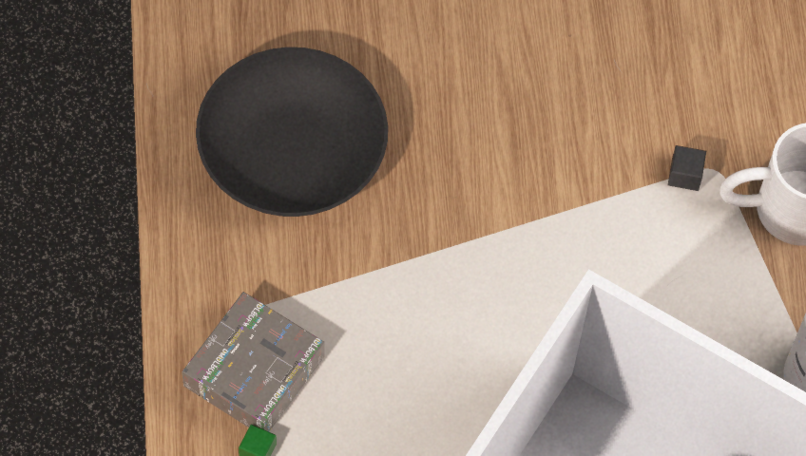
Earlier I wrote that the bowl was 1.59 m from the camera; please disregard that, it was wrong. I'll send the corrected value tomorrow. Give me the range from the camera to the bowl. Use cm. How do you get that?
True size: about 15.3 cm
Edge pixels: (196, 131), (387, 131)
Size in pixels = 387 - 196 = 191 px
Focal length: about 2580 px
Distance from the camera = focal length * true size / size in pixels = 2580 * 15.3 / 191 = 206.7 cm
